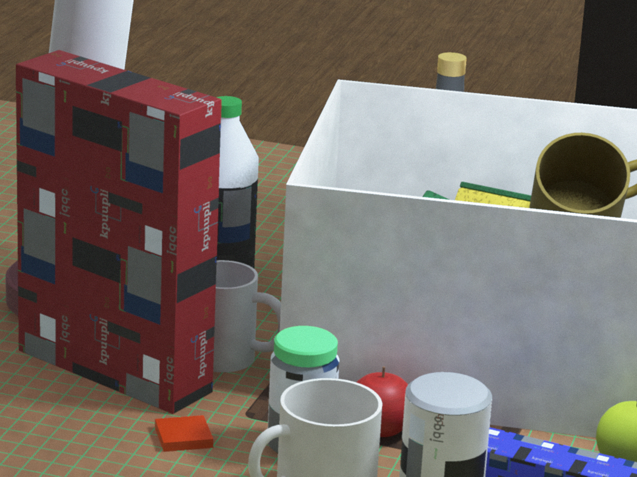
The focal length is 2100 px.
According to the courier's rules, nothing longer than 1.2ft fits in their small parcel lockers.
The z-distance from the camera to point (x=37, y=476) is 6ft.
